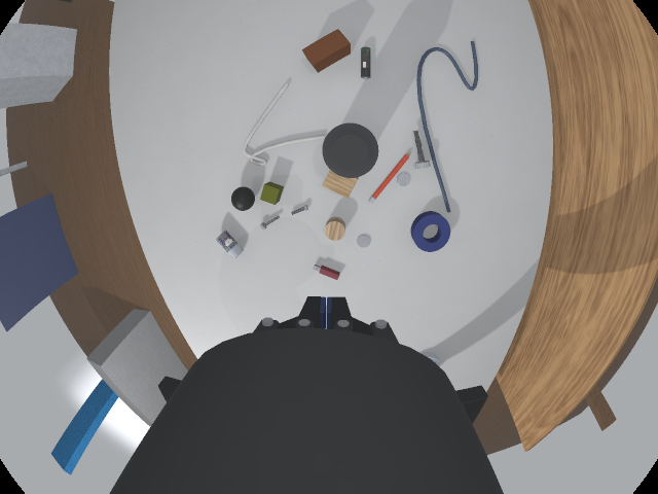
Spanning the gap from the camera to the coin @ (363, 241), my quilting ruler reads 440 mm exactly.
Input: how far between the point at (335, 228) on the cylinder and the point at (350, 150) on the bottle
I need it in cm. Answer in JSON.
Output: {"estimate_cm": 21.6}
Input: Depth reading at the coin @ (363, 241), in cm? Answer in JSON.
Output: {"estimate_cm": 44}
